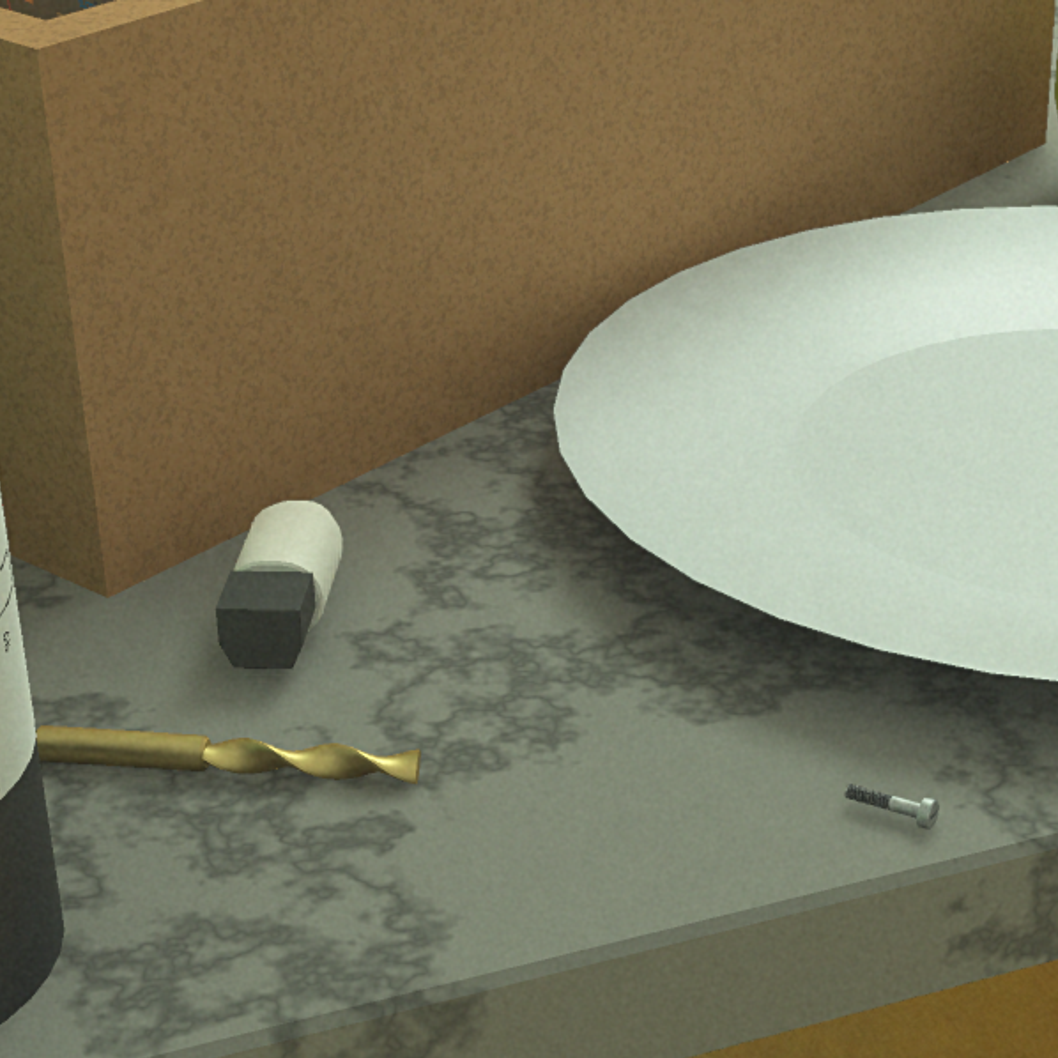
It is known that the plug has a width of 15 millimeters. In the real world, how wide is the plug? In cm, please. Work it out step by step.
True size ≈ 1.5 cm (as stated)
No estimate is needed, so the answer is 1.5 cm.
